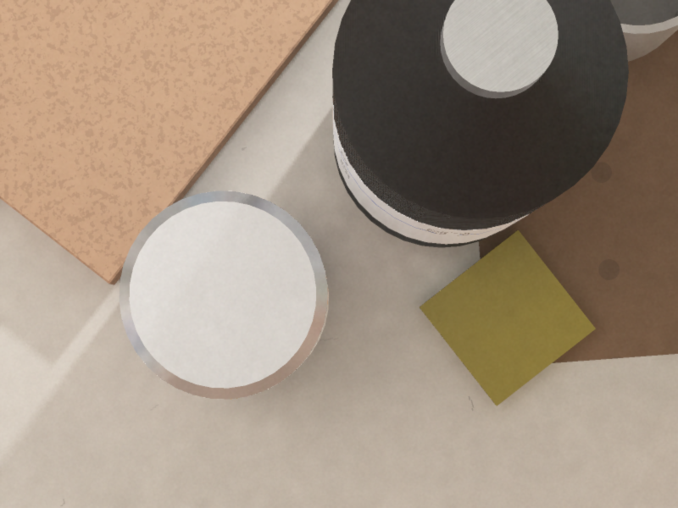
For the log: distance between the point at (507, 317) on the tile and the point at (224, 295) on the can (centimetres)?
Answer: 15 cm
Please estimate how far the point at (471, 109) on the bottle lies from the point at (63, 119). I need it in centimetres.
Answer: 29.9 cm
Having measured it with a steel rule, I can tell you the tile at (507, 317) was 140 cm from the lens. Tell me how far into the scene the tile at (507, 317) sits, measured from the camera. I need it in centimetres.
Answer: 140 cm
